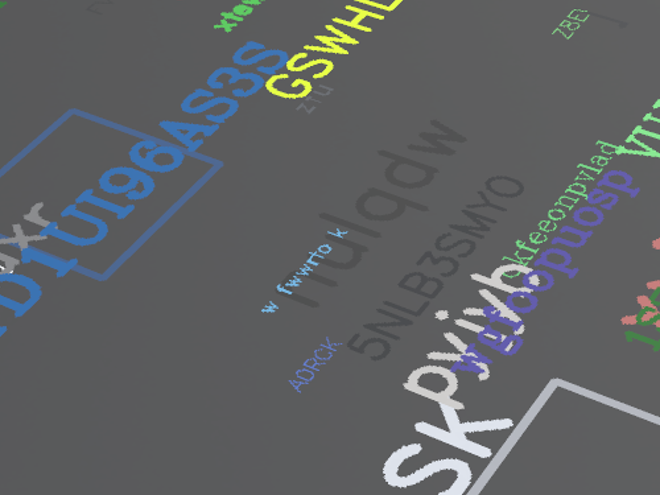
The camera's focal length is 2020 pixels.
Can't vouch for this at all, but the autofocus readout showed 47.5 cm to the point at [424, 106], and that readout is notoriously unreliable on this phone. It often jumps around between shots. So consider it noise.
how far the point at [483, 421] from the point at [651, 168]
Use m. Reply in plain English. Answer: The distance is about 0.045 metres.
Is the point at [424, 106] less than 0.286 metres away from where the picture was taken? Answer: yep
